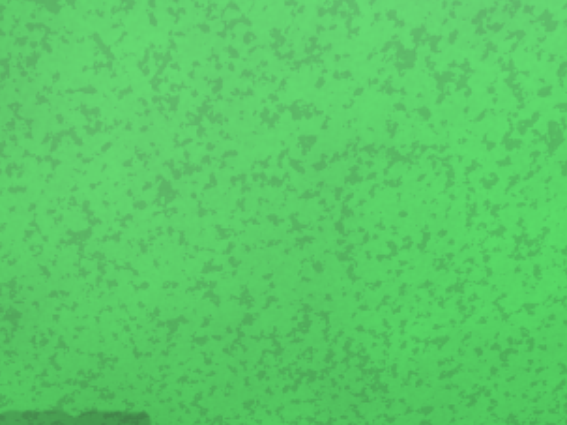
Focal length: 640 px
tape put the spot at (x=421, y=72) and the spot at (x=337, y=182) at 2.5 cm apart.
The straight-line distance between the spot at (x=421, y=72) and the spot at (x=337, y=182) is 2.5 cm.
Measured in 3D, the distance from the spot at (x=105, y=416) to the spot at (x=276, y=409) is 4 cm.
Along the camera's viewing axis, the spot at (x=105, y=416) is 14.3 cm out.
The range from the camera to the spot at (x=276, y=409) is 15.3 cm.
